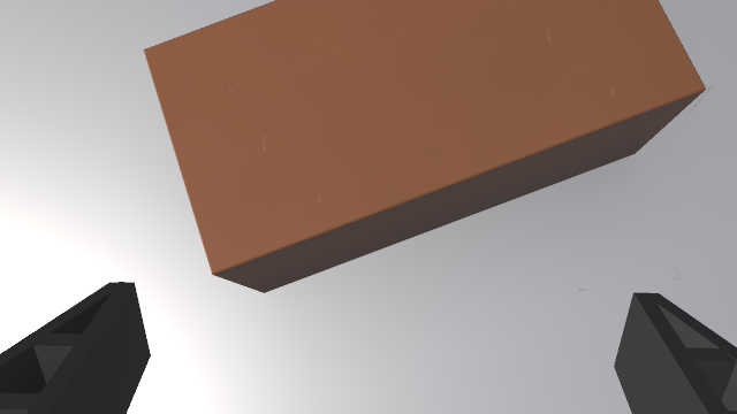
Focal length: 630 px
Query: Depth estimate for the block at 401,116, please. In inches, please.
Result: 6.2 in.
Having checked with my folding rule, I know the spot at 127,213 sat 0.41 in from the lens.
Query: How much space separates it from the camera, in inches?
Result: Roughly 8.4 in. The 0.41 in figure must have the wrong number or unit.
